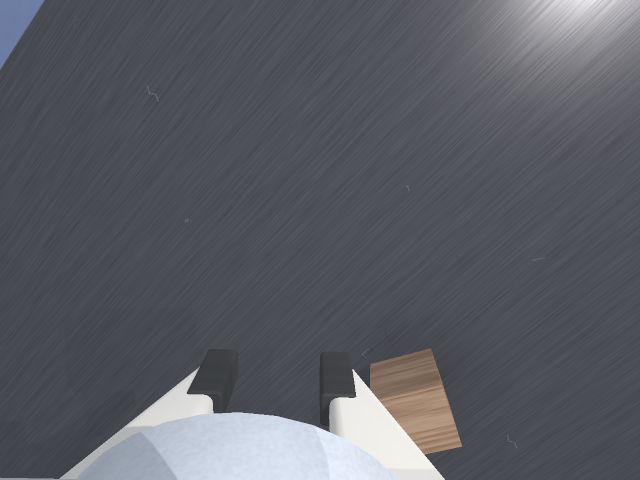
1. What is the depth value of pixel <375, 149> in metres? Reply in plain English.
Roughly 0.186 metres from the viewpoint.
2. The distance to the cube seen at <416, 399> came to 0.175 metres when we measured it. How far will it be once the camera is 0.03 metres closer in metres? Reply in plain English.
That comes to 0.145 metres.
